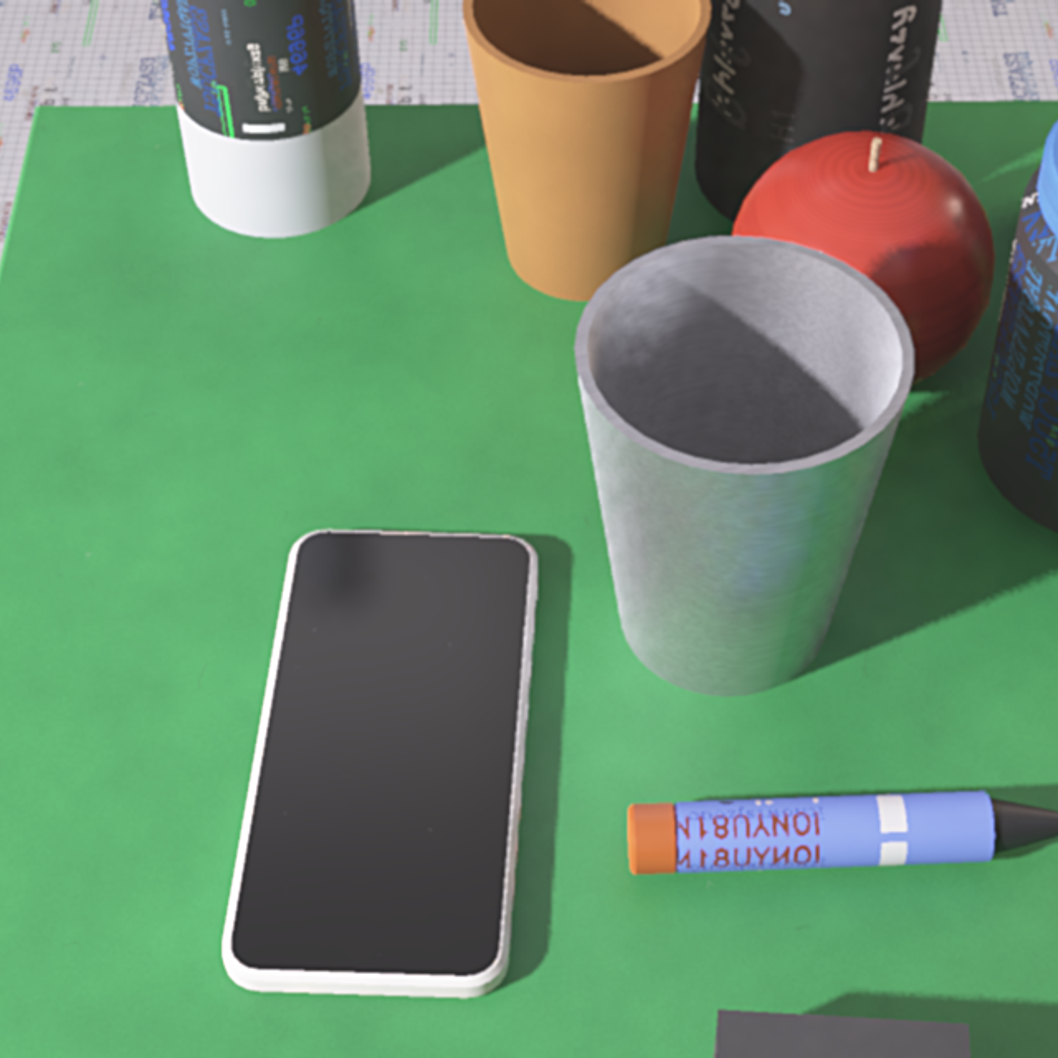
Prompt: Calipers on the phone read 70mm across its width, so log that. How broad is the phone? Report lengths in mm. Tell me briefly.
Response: It's 70 millimeters, as stated.

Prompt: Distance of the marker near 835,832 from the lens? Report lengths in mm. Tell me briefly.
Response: That's 557 millimeters.

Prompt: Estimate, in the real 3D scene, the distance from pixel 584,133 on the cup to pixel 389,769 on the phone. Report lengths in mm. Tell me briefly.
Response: Straight line: 199 millimeters.

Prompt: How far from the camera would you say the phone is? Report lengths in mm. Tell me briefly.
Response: That's 577 millimeters.

